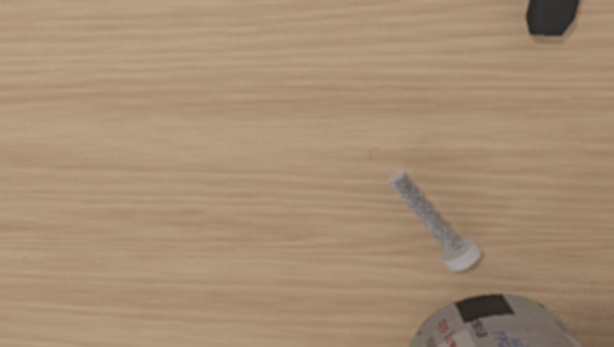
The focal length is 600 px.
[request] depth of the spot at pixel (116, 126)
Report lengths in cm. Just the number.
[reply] 26.3
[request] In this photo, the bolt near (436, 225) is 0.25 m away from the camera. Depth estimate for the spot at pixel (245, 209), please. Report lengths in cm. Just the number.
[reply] 25.7
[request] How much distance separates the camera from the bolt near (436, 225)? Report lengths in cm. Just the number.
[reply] 25
